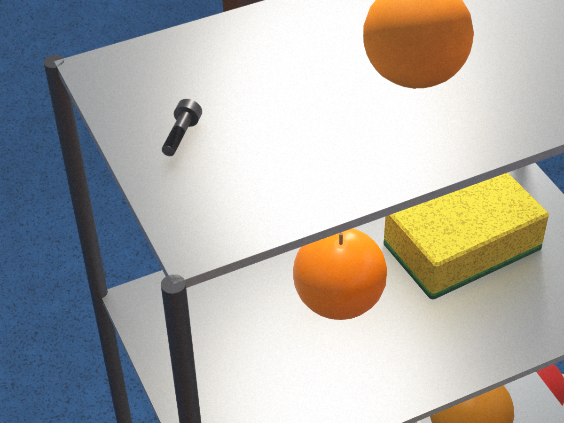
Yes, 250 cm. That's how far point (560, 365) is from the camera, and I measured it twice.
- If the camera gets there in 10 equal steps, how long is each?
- 25 cm
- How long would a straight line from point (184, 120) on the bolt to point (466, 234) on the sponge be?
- 28.7 cm
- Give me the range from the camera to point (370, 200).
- 64.4 cm
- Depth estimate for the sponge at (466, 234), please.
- 87.5 cm
